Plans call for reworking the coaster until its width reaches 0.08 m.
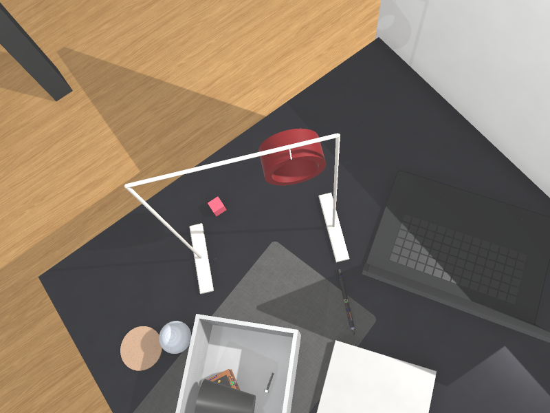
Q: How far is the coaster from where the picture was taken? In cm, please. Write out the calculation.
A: True size ≈ 9.1 cm
Edges: (120, 348), (161, 348)
Size in the image = 161 - 120 = 41 px
Focal length ≈ 480 px
Distance from the camera = focal length * true size / size in the image = 480 * 9.1 / 41 = 106.5 cm
